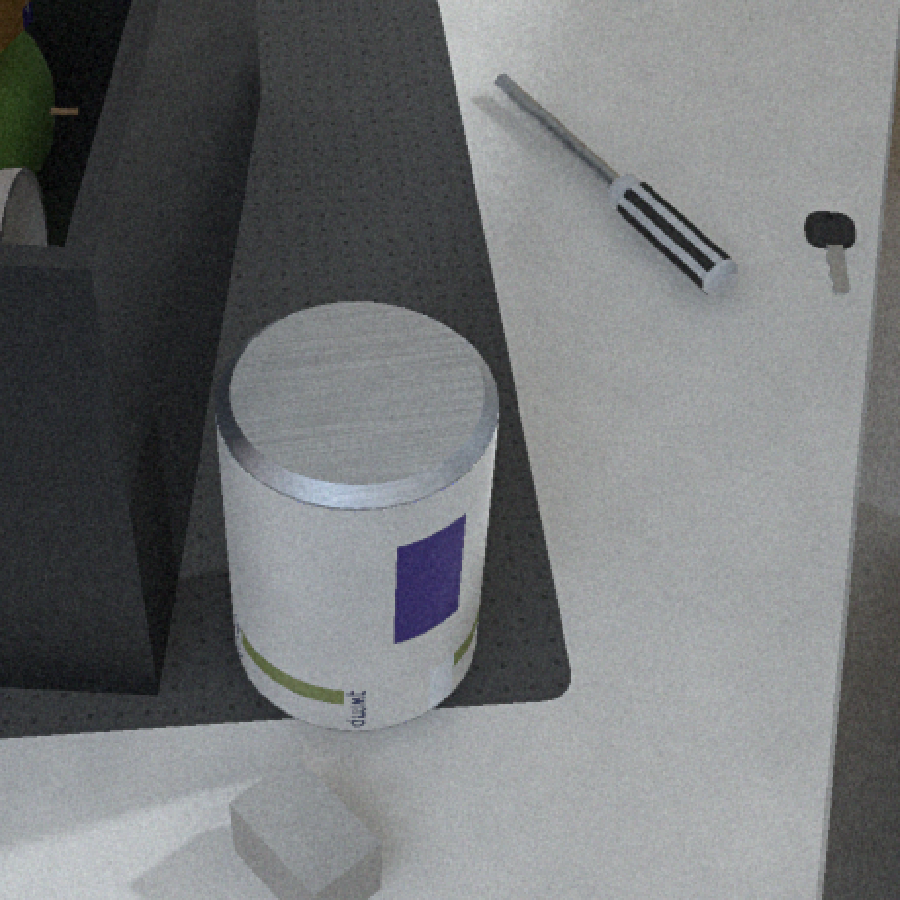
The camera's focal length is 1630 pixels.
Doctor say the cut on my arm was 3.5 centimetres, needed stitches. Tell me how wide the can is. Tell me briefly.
7 centimetres wide.

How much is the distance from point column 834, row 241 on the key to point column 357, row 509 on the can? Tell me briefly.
Around 30.5 centimetres.

